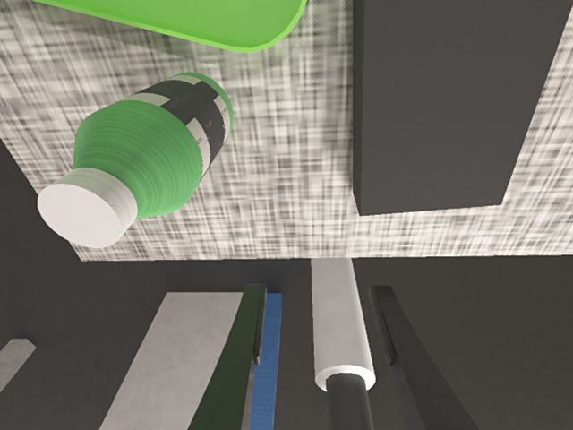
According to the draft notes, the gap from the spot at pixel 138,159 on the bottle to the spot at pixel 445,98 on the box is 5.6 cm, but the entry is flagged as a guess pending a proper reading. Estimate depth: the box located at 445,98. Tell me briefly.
17.2 cm.

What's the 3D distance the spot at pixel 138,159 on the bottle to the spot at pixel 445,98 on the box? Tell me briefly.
Approximately 17.6 cm.

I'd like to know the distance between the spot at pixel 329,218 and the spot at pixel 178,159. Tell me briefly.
About 17.4 cm, straight-line.

